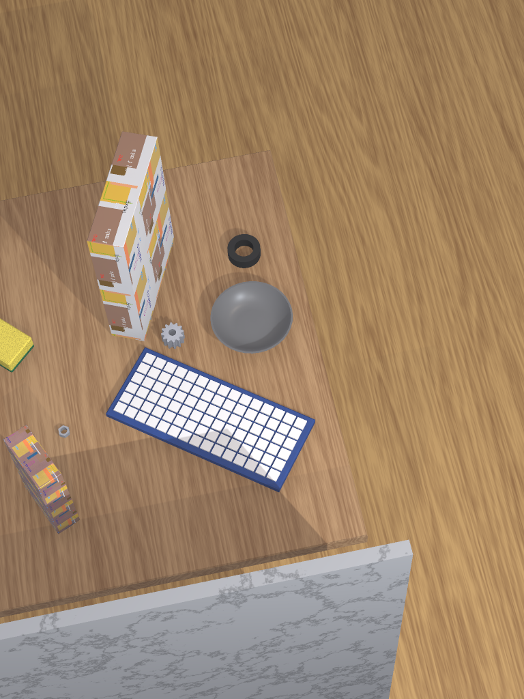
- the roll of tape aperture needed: 0.05 m
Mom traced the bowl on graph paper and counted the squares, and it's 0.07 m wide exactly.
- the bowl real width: 0.07 m
